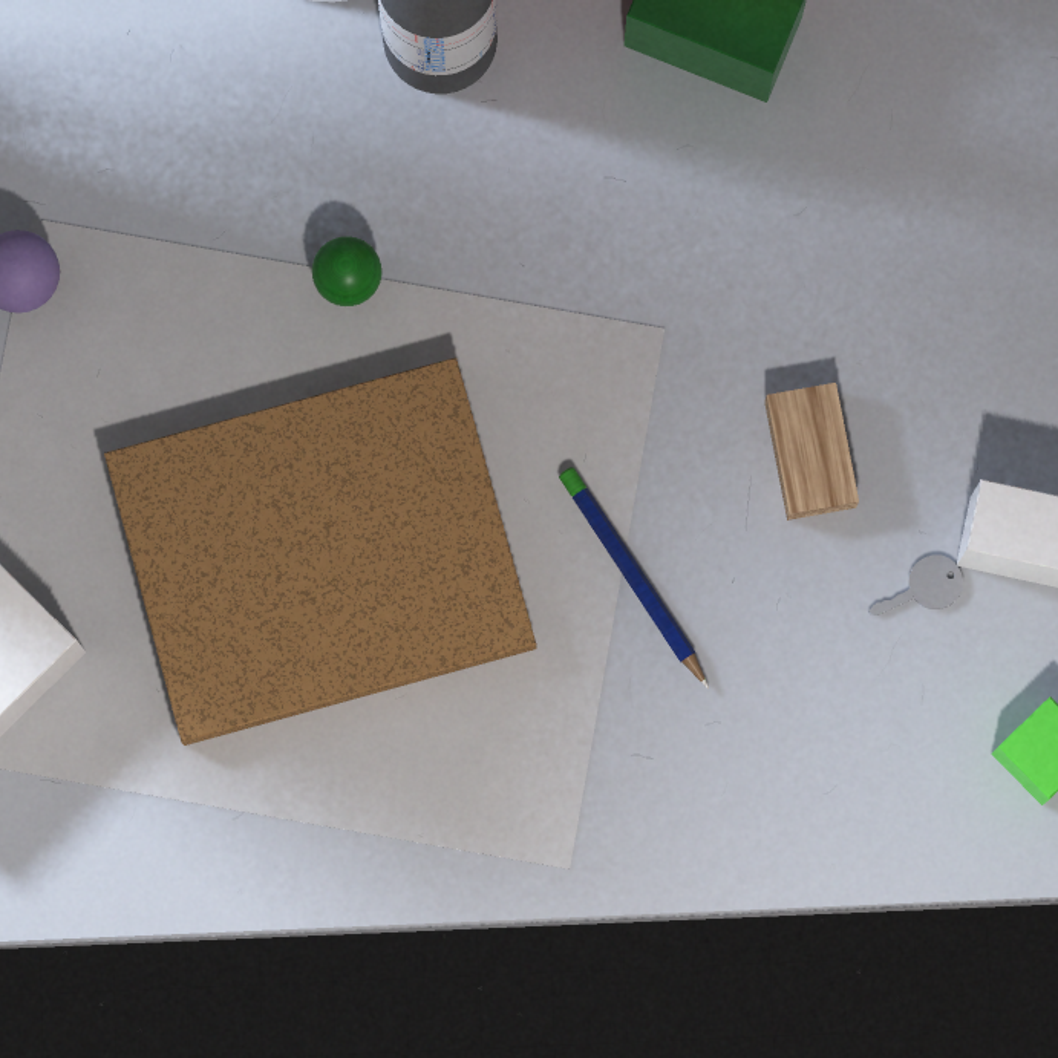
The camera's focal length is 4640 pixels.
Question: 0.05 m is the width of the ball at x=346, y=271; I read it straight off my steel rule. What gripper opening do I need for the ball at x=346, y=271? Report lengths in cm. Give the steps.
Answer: Physical span ~ 5.0 cm (from the question)
There's nothing to calculate: the width is 5.0 cm.
